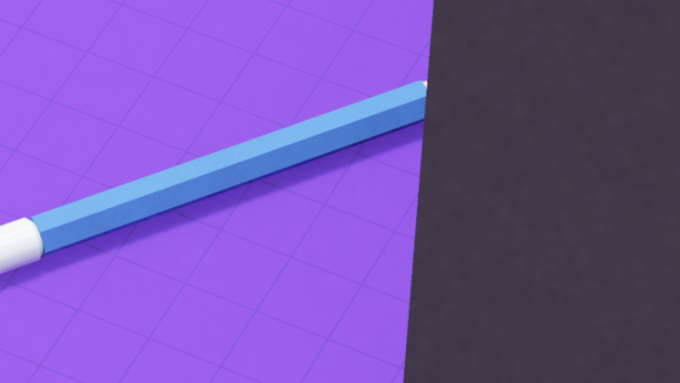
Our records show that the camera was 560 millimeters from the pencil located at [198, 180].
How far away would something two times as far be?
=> 1120 millimeters
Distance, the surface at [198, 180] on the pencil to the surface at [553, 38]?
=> 148 millimeters
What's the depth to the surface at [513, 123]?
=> 434 millimeters
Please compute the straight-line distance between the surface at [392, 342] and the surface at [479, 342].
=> 81 millimeters
